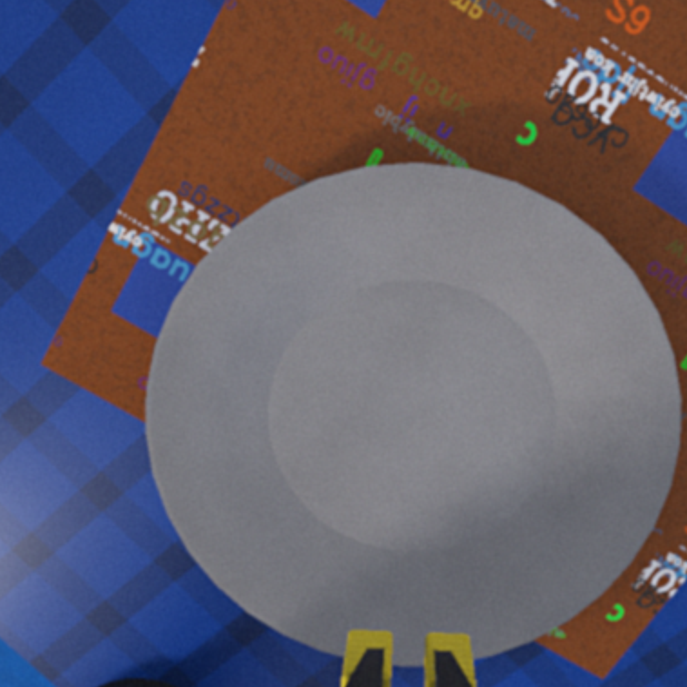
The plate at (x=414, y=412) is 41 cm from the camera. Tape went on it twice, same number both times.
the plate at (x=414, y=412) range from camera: 41 cm
